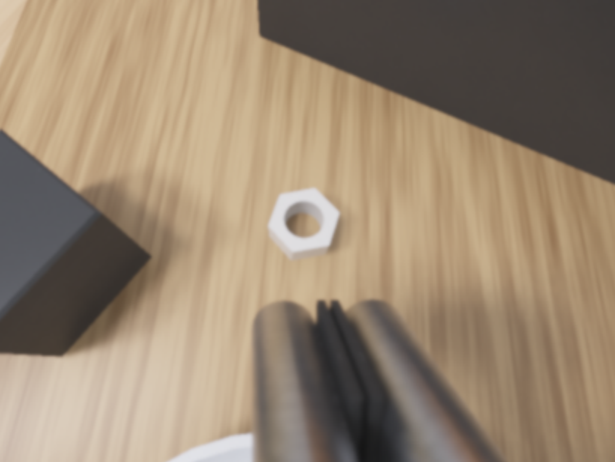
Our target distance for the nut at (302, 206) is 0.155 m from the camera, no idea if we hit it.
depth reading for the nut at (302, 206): 0.17 m
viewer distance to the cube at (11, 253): 0.107 m
